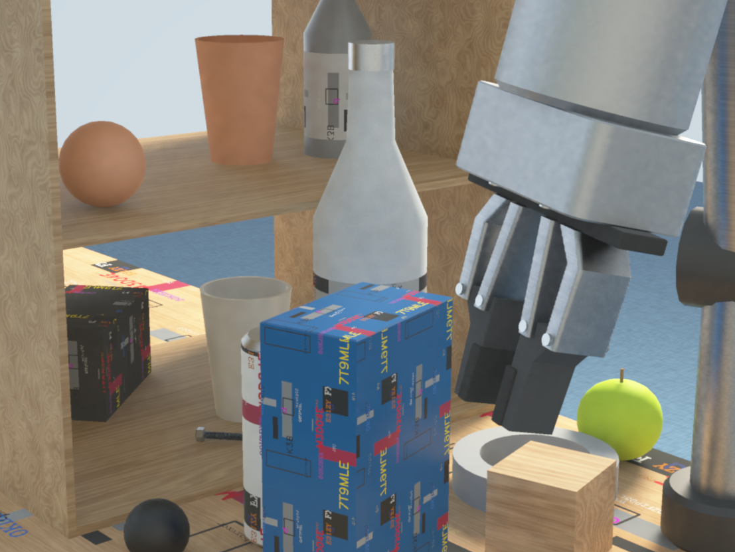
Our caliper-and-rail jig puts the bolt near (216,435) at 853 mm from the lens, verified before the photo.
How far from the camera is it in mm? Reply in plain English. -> You said it's 853 mm.
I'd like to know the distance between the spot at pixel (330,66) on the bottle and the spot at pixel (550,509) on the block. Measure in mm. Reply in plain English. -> Straight line: 348 mm.
